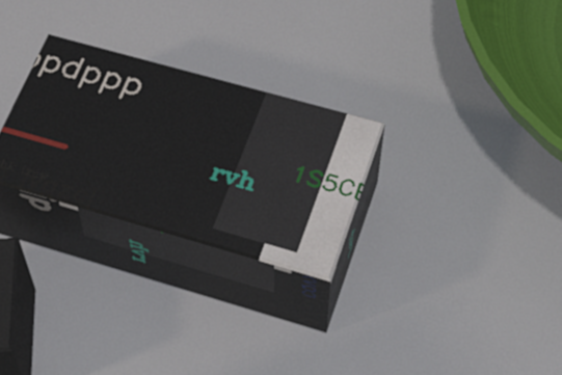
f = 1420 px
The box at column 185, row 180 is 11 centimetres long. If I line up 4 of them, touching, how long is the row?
44 centimetres.

